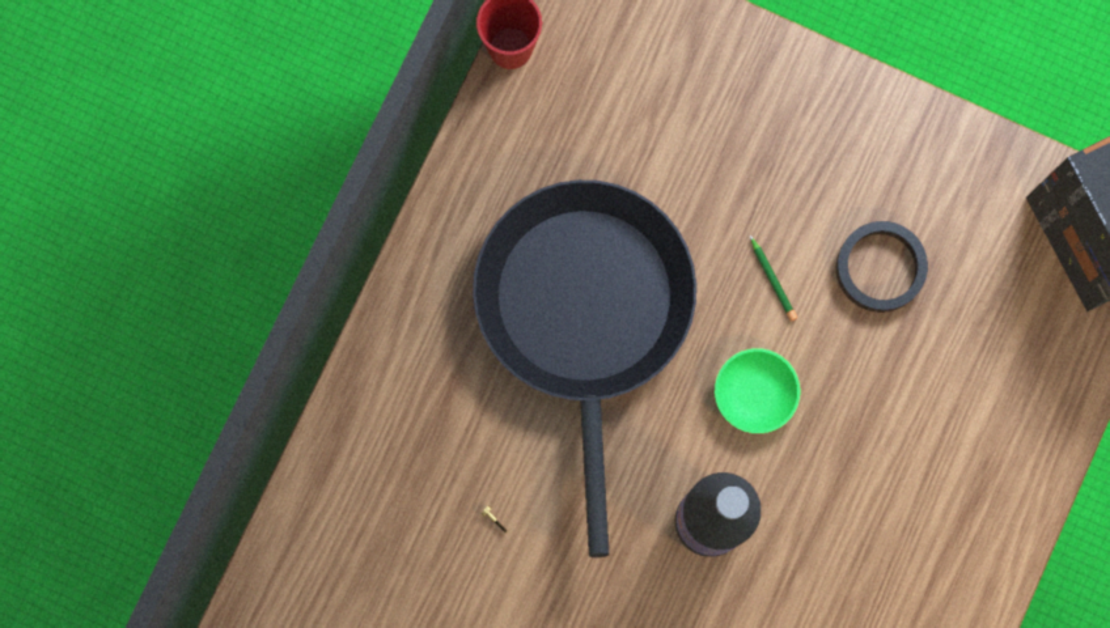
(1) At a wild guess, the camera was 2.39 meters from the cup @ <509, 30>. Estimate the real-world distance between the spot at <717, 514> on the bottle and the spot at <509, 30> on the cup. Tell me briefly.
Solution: About 0.64 meters apart.
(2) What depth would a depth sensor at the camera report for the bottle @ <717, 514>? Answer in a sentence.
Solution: I'd say 2.26 meters.
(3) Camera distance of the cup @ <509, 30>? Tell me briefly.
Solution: 2.59 meters from the camera.
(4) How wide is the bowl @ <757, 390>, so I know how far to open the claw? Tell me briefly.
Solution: 0.09 meters
